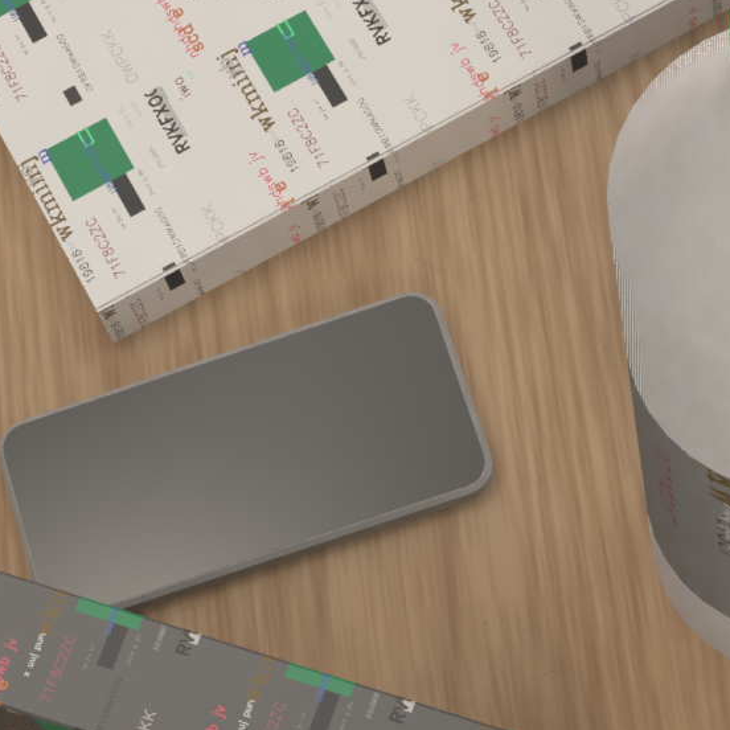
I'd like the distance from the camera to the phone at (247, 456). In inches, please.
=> Relative to the camera, the phone at (247, 456) sits at a depth of 36.4 inches.
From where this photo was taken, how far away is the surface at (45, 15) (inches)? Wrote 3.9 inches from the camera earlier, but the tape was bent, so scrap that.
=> The surface at (45, 15) sits 38.3 inches from the camera.
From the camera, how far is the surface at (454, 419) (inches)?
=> The distance from the camera to the surface at (454, 419) is 36.3 inches.
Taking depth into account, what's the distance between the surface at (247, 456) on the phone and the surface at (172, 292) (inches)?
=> The direct distance between the surface at (247, 456) on the phone and the surface at (172, 292) works out to 2.3 inches.
